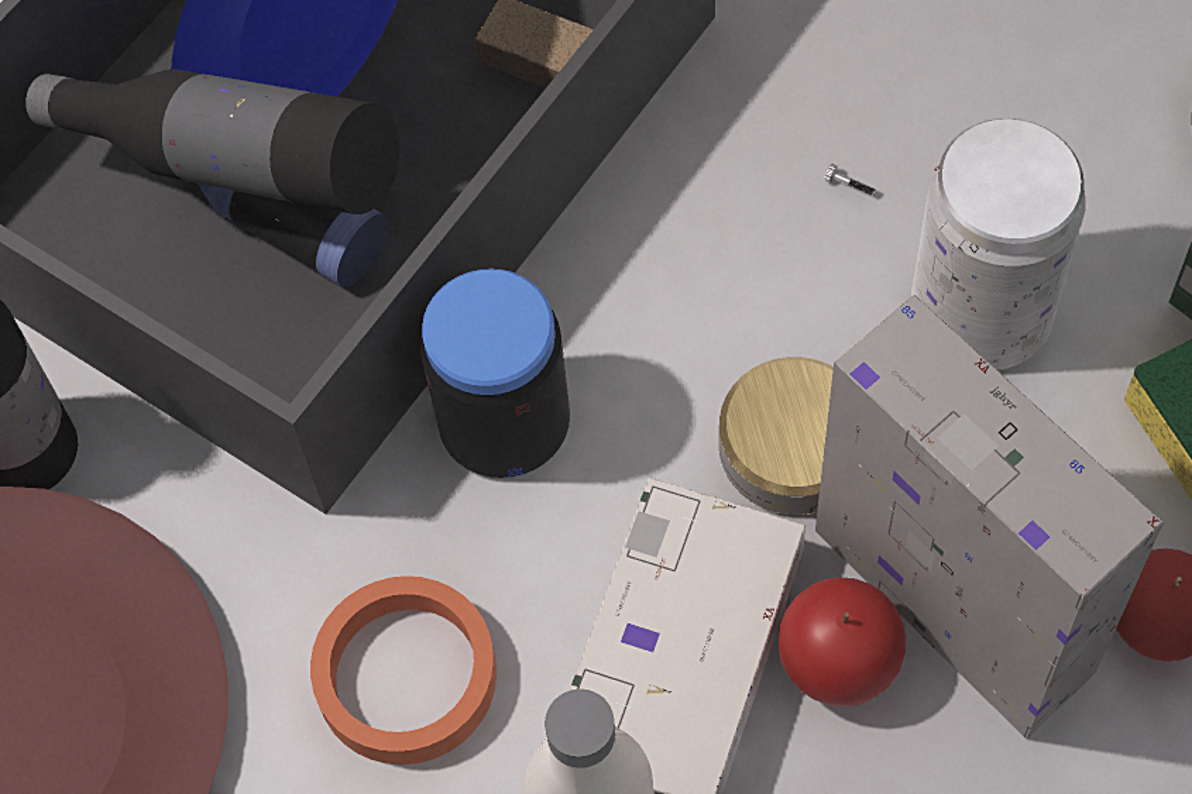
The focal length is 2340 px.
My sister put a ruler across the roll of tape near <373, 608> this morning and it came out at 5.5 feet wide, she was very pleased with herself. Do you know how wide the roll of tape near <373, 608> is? It looks closer to 0.3 feet, so I'd double-check that 5.5 feet.
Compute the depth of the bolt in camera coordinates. 4.6 feet.
